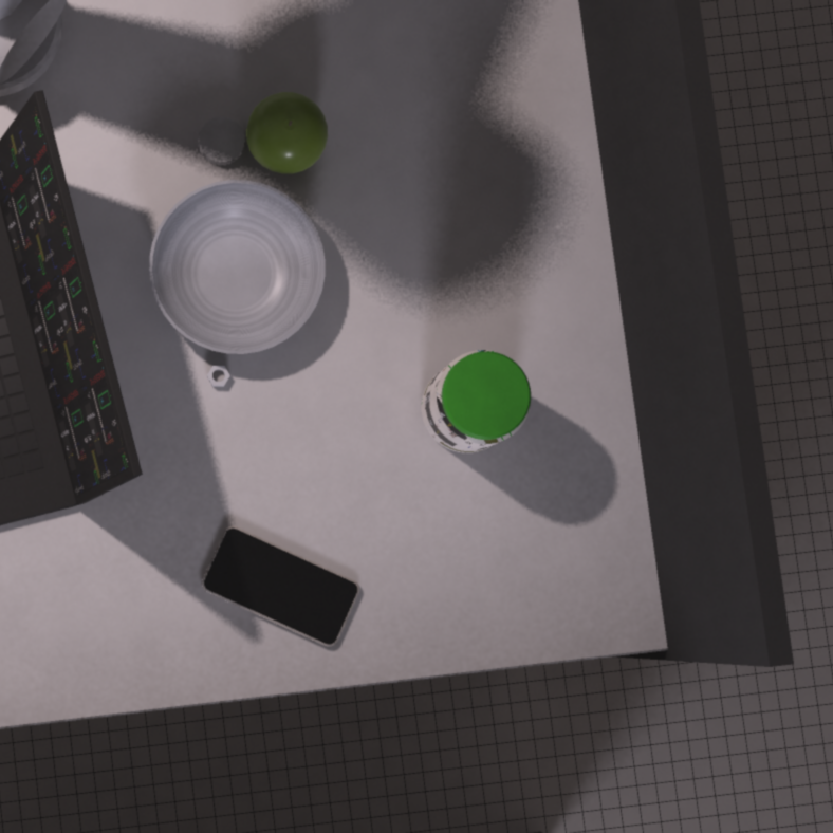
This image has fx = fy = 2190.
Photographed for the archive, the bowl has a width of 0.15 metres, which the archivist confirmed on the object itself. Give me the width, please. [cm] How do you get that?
Physical size = 15.0 cm (given)
No estimate is needed, so the answer is 15.0 cm.
